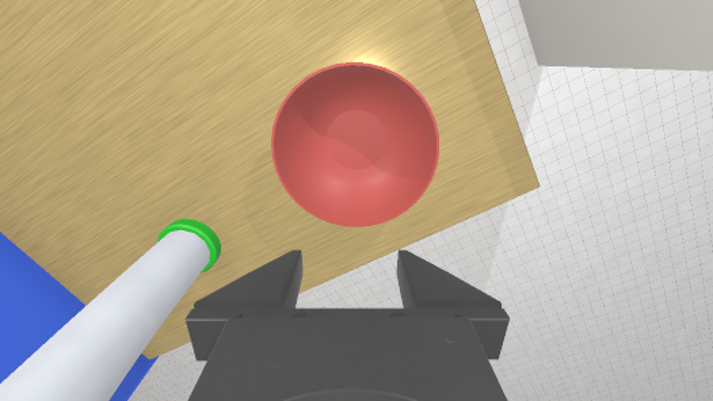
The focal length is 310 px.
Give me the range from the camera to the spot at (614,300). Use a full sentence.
Measured from the camera, the spot at (614,300) is 131.4 cm away.
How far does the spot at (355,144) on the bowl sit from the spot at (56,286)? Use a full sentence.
In the real scene, the spot at (355,144) on the bowl and the spot at (56,286) are separated by 56.7 cm, point to point.
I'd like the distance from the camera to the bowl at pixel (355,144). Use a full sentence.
Relative to the camera, the bowl at pixel (355,144) sits at a depth of 41.1 cm.
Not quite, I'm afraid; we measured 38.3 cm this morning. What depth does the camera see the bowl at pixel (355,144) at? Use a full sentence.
Measured from the camera, the bowl at pixel (355,144) is 38.3 cm away.
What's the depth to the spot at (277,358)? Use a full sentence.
The camera is separated from the spot at (277,358) by 8 cm.
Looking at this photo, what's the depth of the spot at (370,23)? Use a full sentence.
Seen from the camera, the spot at (370,23) lies at a depth of 33.2 cm.
